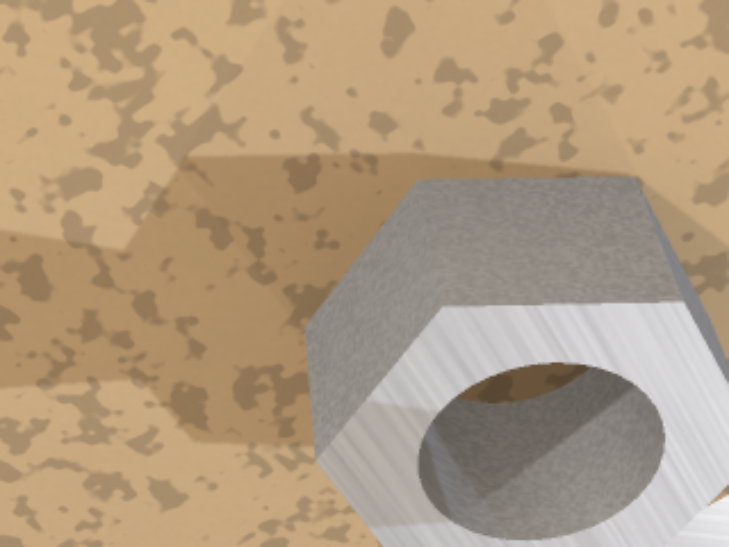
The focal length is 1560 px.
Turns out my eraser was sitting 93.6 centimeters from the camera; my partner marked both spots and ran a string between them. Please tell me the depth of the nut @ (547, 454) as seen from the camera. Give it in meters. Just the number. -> 0.143
